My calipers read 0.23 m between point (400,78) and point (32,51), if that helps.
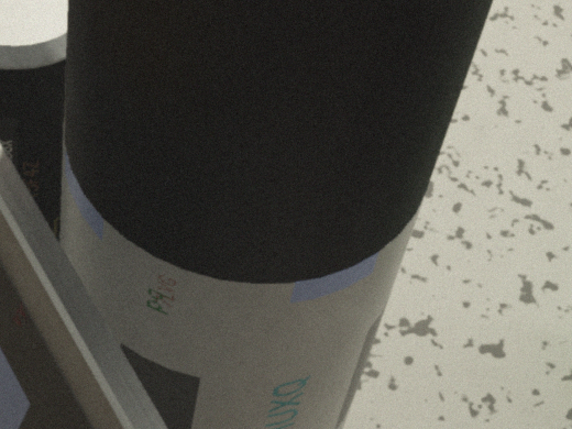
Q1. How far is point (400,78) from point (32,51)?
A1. 0.23 m

